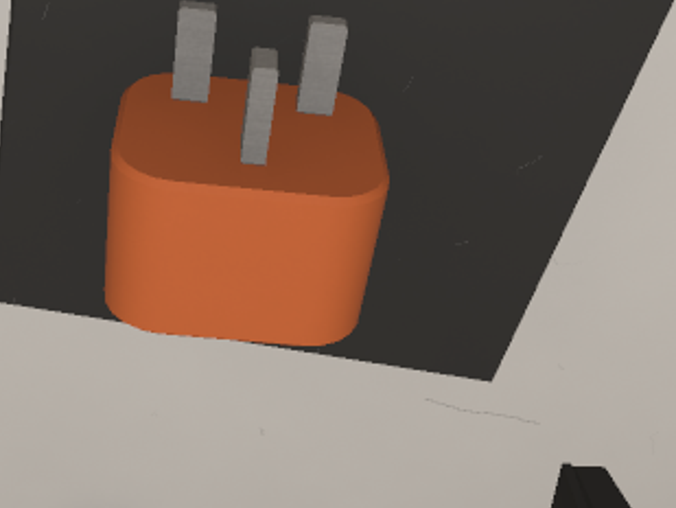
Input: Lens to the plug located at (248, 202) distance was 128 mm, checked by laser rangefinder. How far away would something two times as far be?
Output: 256 mm
